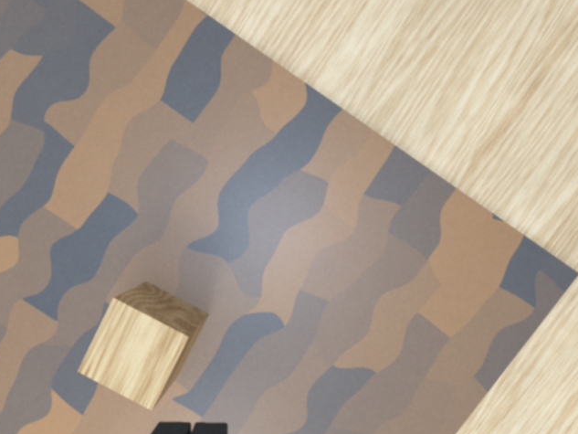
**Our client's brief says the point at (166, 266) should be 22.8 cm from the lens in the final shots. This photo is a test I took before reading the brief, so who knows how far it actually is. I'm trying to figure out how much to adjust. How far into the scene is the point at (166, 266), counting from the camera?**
26.1 cm

